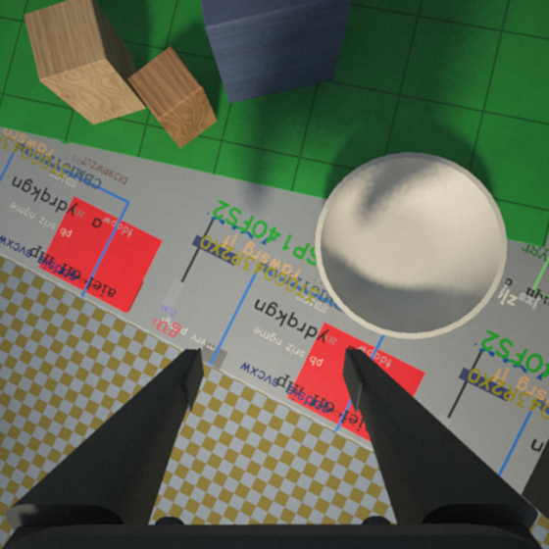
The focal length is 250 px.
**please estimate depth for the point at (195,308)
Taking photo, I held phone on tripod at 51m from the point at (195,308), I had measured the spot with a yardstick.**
I think there's been a mix-up: it looks like 0.171m, not 51m.

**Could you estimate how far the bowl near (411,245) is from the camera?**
About 0.159m from the camera.

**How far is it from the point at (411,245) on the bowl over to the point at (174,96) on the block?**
I get 0.166m.

